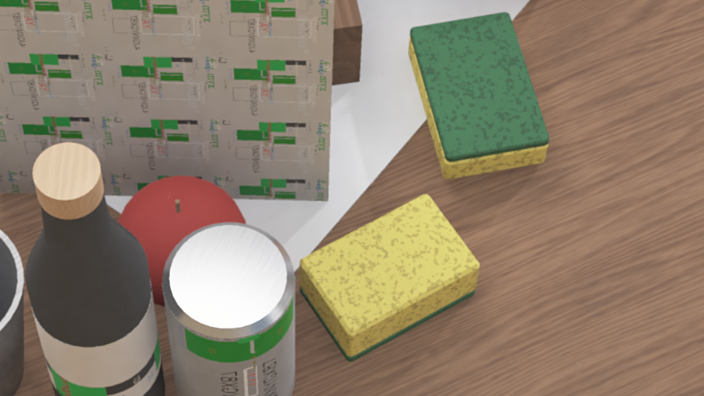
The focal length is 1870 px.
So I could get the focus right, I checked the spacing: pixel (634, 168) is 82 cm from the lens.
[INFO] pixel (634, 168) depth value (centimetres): 82
